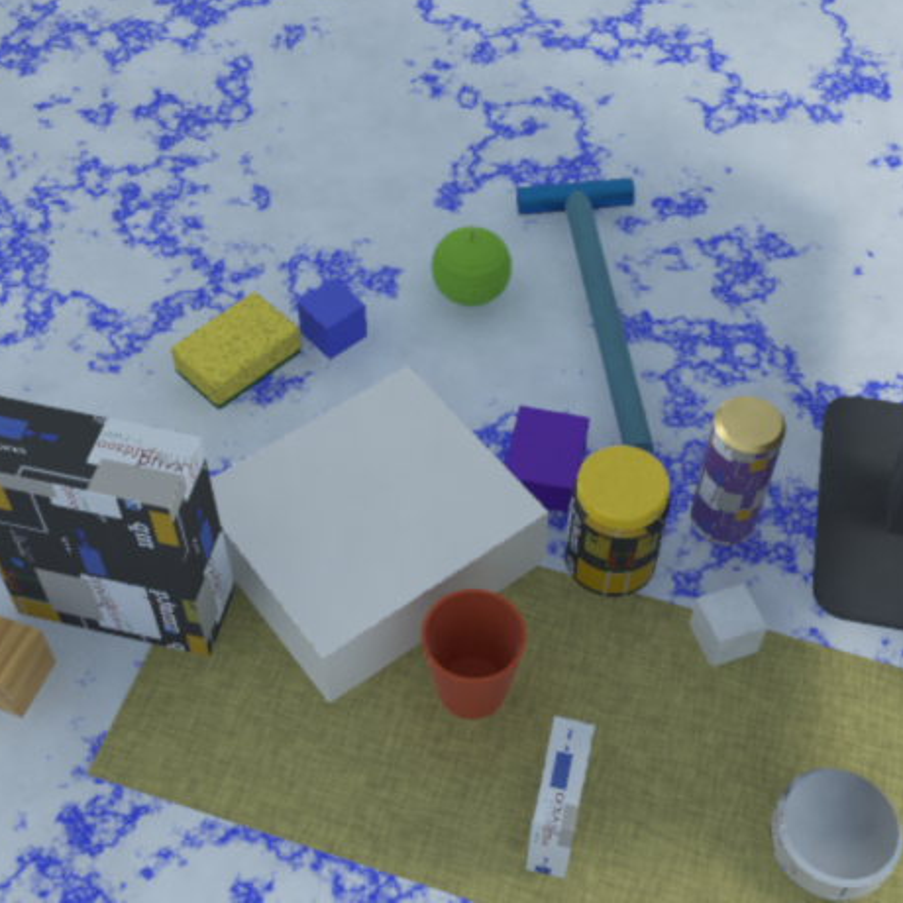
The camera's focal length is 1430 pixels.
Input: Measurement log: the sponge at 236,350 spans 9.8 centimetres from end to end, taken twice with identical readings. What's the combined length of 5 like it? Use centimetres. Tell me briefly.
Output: That would be 49 centimetres.
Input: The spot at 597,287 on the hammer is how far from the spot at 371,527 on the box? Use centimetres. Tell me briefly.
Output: Straight line: 33.8 centimetres.
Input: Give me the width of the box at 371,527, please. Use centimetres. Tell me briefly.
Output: 20.8 centimetres wide.
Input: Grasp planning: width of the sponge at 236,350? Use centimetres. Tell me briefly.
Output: 6.7 centimetres
